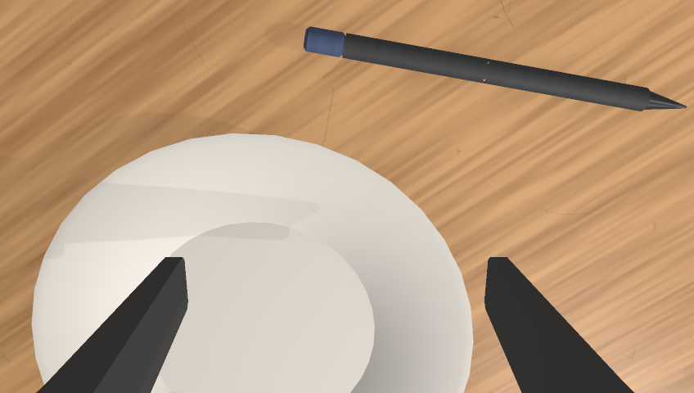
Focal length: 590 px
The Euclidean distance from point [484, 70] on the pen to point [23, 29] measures 5.6 in.
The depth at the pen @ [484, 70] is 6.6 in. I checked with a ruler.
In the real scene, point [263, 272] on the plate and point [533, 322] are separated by 3.7 in, point to point.
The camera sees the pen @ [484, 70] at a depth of 6.6 in.
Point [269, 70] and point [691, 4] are 4.8 in apart.
